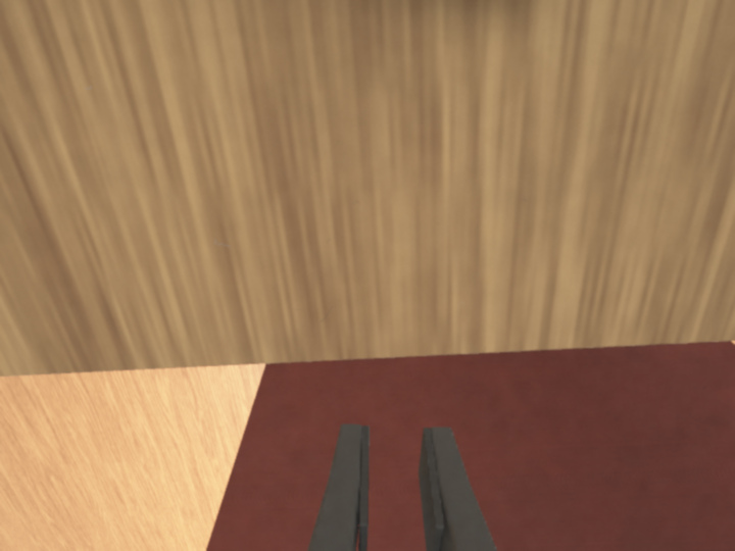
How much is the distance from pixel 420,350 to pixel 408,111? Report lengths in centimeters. 9.6 cm
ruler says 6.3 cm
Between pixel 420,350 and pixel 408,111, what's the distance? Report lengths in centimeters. 6.3 cm
